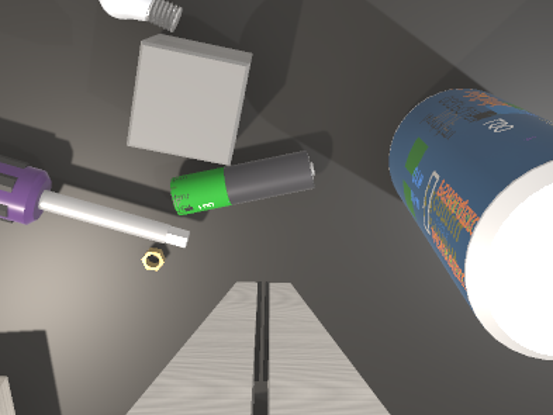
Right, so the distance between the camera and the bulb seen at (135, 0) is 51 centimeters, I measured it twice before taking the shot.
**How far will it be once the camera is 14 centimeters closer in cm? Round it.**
37 centimeters.

